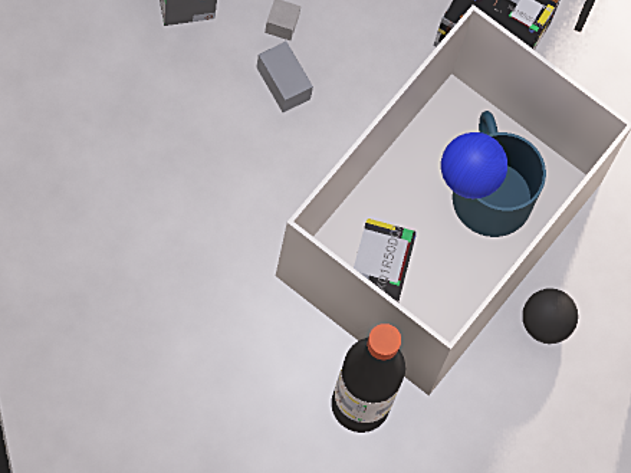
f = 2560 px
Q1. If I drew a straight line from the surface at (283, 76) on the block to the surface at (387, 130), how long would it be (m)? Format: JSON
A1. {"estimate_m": 0.14}

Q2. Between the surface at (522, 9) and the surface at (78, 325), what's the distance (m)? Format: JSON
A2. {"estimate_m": 0.57}

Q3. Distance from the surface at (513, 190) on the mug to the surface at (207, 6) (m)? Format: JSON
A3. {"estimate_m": 0.37}

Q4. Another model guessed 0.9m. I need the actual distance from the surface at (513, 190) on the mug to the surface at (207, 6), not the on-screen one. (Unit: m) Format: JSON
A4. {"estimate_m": 0.37}

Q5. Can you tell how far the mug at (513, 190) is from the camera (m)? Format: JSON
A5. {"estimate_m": 2.68}

